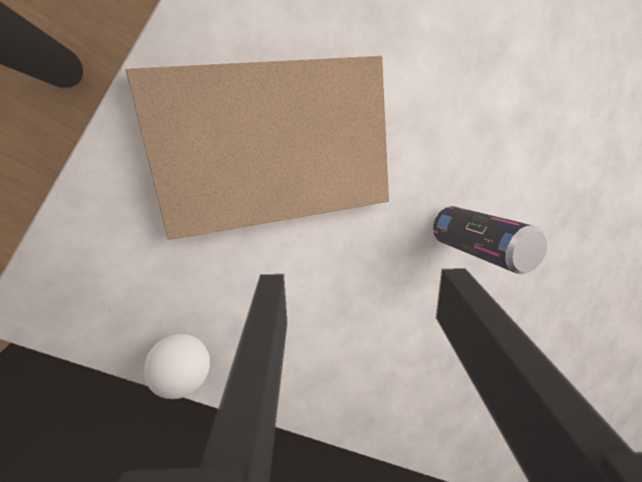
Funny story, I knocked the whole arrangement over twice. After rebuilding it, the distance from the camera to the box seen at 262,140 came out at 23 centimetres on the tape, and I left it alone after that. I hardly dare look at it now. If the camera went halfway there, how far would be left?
11.5 centimetres

